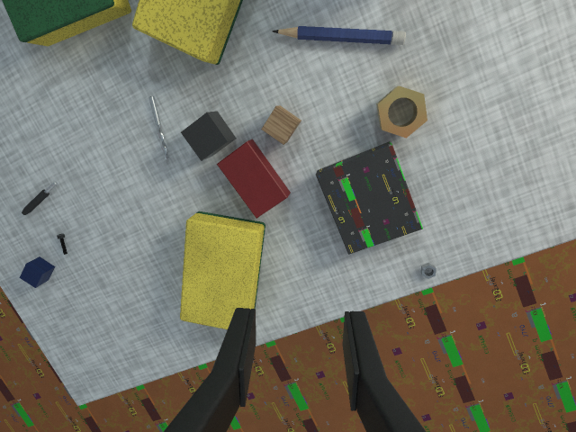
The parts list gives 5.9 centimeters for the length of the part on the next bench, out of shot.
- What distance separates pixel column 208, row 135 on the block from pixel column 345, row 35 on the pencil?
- 14.6 centimeters
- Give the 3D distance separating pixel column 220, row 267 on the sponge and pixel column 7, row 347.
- 180.9 centimeters
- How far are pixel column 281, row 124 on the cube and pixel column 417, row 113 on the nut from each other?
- 11.7 centimeters
